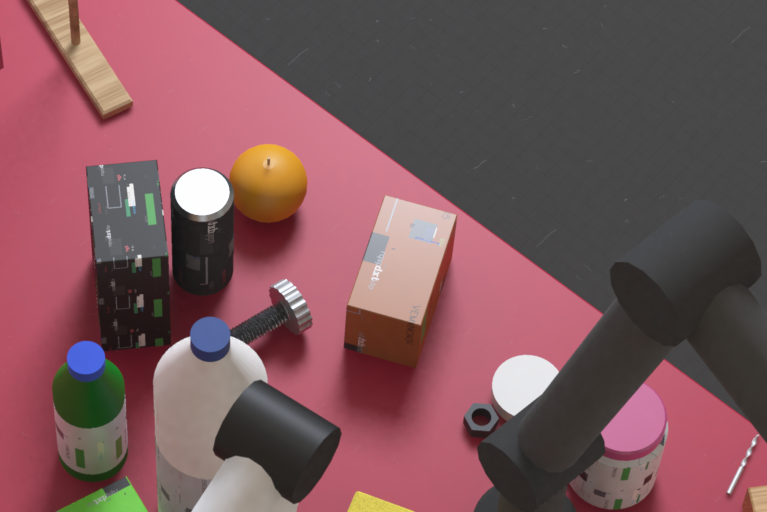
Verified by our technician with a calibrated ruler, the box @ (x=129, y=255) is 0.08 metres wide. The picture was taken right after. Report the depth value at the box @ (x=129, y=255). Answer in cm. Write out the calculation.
True span ≈ 8.0 cm (your figure)
Opposite edges: (92, 259), (167, 251)
Span in pixels = √((167 - 92)² + (259 - 251)²) = 75 px
Focal length ≈ 3100 px
Distance from the camera = focal length × true span / span in pixels = 3100 × 8.0 / 75 = 330.7 cm
